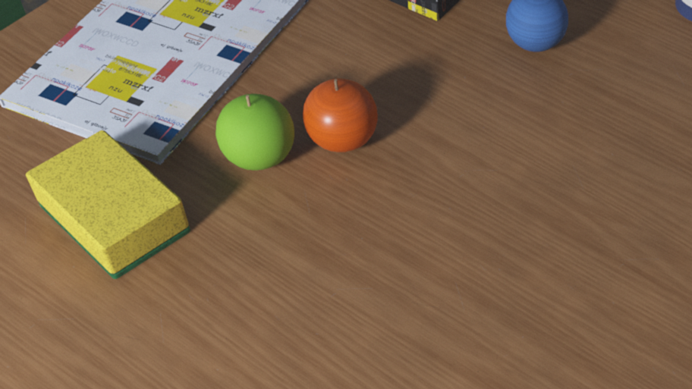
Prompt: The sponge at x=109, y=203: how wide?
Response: Roughly 78 mm

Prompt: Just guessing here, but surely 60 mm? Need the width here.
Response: Roughly 78 mm

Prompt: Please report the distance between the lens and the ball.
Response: Roughly 995 mm

